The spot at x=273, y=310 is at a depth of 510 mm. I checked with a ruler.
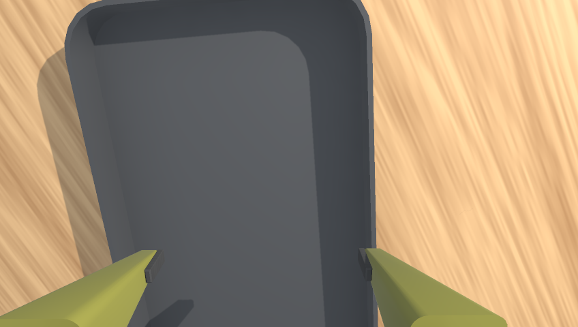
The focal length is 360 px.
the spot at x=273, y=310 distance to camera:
510 mm
